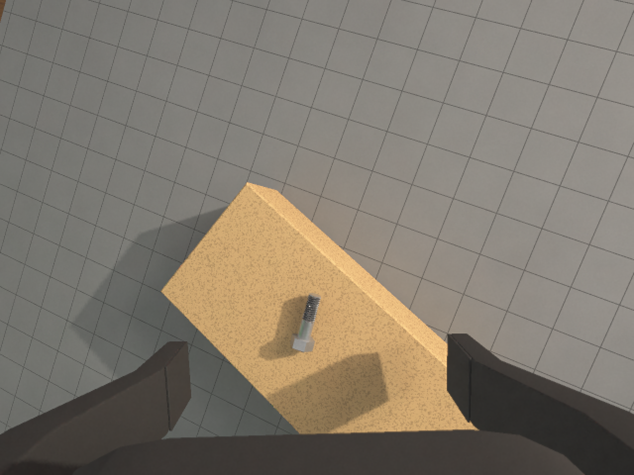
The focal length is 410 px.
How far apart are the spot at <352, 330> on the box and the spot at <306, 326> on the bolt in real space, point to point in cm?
2
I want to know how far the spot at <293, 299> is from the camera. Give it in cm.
18.7
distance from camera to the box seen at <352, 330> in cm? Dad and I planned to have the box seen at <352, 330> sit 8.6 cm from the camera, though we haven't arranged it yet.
18.1
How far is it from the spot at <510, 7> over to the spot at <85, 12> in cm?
25.2
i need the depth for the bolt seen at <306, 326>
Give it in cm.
17.8
